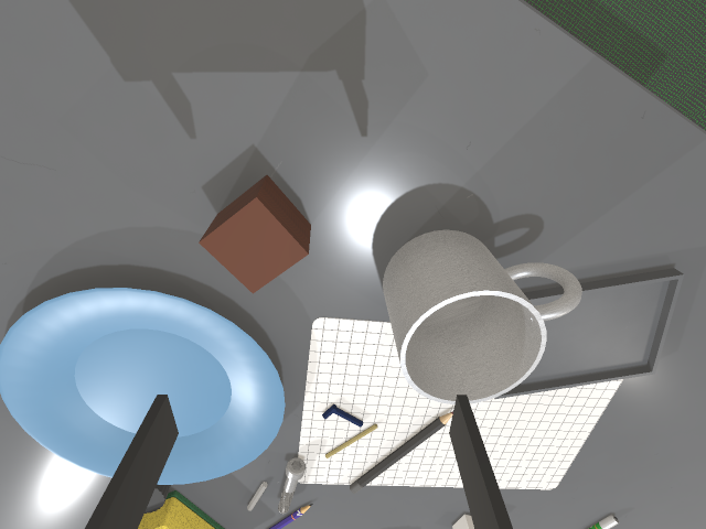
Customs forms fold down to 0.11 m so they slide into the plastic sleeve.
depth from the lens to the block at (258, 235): 0.23 m.
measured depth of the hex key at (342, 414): 0.363 m.
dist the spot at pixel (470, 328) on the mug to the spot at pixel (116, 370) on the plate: 0.288 m.
